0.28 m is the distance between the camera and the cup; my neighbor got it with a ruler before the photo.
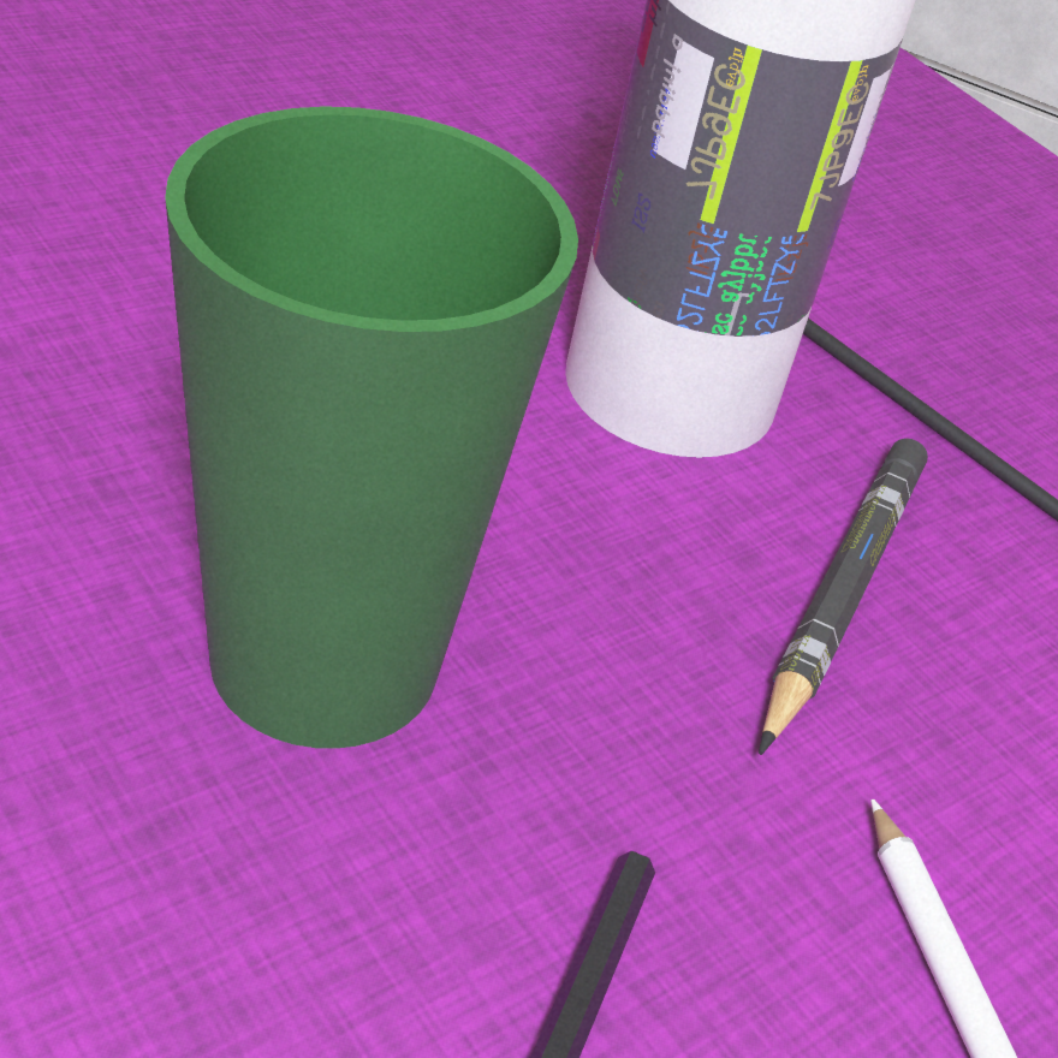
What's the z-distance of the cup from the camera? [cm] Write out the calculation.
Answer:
Distance ≈ 28.0 cm (your figure)
There's nothing to calculate: the depth is 28.0 cm.
